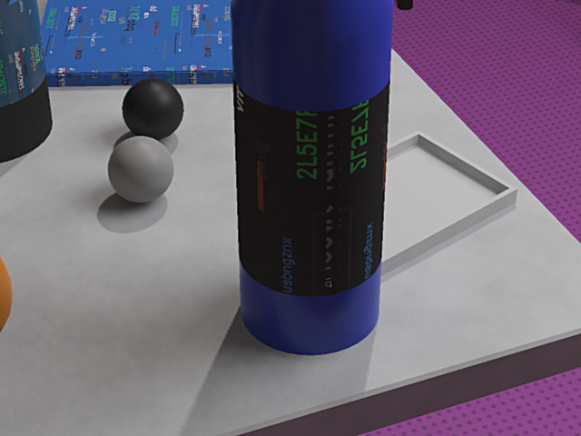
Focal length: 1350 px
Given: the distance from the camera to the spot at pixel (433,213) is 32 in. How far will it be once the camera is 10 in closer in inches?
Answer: 22
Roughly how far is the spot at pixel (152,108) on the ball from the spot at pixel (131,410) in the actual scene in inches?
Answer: 9.5
